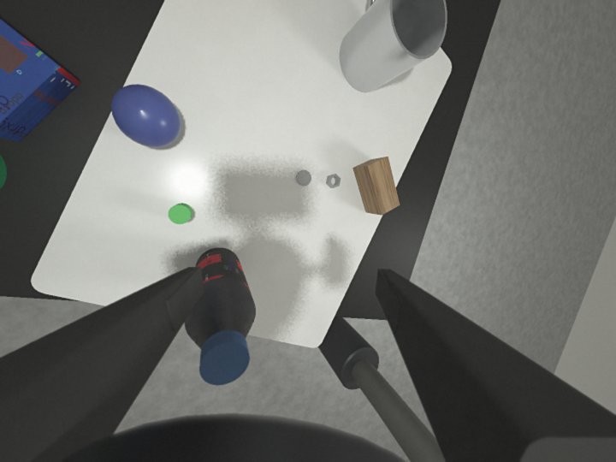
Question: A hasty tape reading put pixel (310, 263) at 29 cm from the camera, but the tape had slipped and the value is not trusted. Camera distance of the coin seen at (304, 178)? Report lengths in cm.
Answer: 33 cm.

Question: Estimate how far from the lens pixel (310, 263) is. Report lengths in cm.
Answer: 36 cm.

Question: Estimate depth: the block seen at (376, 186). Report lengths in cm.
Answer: 34 cm.

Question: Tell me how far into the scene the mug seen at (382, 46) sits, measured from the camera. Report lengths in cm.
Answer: 25 cm.

